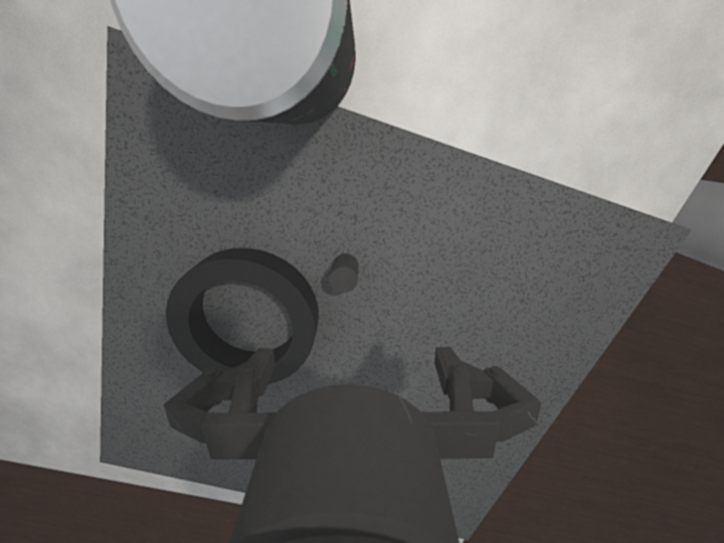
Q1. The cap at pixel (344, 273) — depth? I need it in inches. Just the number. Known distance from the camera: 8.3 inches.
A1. 8.3

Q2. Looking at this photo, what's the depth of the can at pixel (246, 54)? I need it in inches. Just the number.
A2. 3.9

